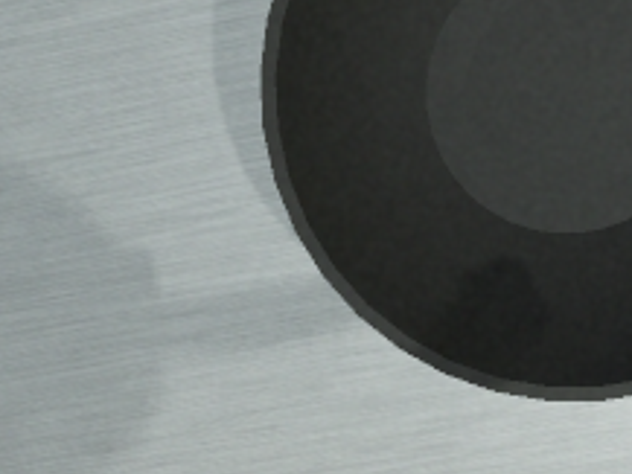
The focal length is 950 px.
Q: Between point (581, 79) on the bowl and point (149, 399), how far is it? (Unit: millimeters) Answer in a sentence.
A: The 3D distance between point (581, 79) on the bowl and point (149, 399) comes to 133 millimetres.
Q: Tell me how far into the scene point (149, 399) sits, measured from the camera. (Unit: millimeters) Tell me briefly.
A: The camera is separated from point (149, 399) by 251 millimetres.
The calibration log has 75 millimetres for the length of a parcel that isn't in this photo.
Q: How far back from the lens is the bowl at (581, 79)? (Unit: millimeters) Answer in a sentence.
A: In camera coordinates, the bowl at (581, 79) has a depth of 210 millimetres.
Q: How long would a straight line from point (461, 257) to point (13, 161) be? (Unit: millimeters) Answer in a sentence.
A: Measured point to point, point (461, 257) and point (13, 161) are 113 millimetres apart.
